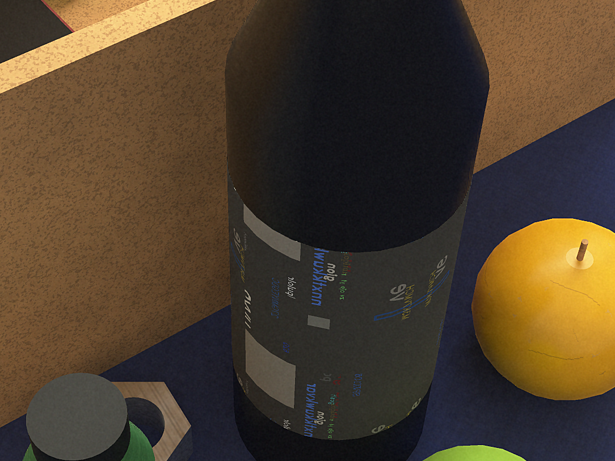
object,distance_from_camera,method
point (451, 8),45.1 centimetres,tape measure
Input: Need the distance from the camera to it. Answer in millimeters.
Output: 451 millimeters
